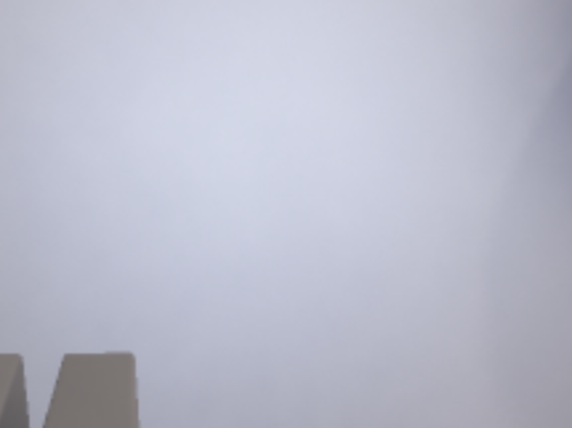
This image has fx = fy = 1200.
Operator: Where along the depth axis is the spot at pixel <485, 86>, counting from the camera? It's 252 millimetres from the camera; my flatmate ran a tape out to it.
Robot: 252 millimetres
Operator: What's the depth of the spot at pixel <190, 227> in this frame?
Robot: 240 millimetres
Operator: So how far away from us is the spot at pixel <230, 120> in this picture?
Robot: 241 millimetres
